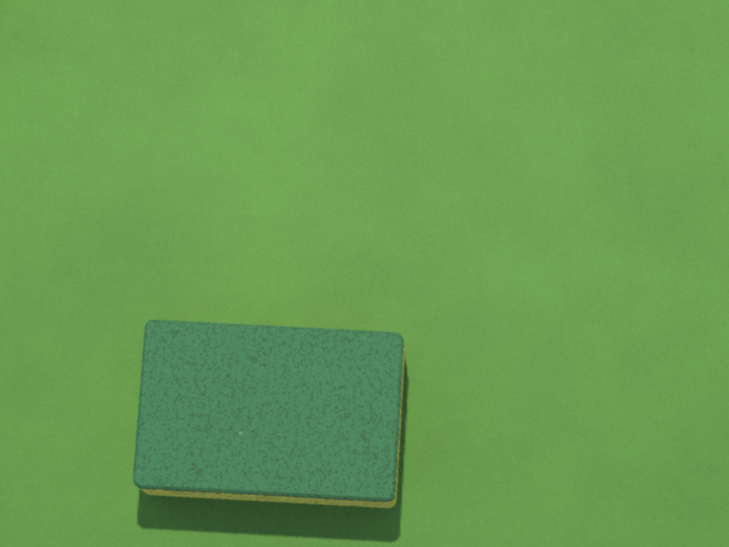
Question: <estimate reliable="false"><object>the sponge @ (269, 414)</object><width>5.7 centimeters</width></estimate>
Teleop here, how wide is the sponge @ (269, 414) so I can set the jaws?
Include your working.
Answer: Depth ≈ 78.4 cm
Endpoints: (264, 501), (273, 326)
Apparent size = √((273 - 264)² + (501 - 326)²) = 175 px
Focal length ≈ 2220 px
True size = depth · apparent size / focal length = 78.4 · 175 / 2220 = 6.2 cm
